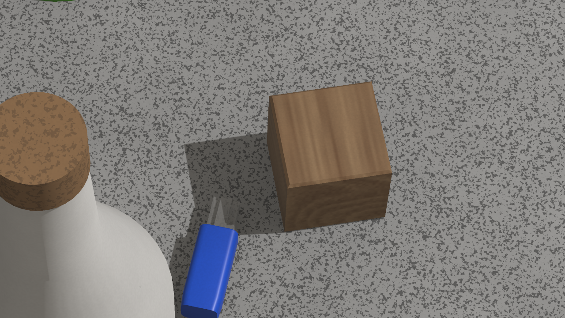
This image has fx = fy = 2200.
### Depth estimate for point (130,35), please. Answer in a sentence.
In camera coordinates, point (130,35) has a depth of 99.4 centimetres.

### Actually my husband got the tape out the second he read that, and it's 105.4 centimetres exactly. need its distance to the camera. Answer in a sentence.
Seen from the camera, point (130,35) lies at a depth of 105.4 centimetres.

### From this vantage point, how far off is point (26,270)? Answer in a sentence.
Measured from the camera, point (26,270) is 71.7 centimetres away.

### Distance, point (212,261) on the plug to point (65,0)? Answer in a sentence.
Measured in 3D, the distance from point (212,261) on the plug to point (65,0) is 16.2 centimetres.

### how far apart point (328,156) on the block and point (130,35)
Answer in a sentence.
Measured in 3D, the distance from point (328,156) on the block to point (130,35) is 13.5 centimetres.

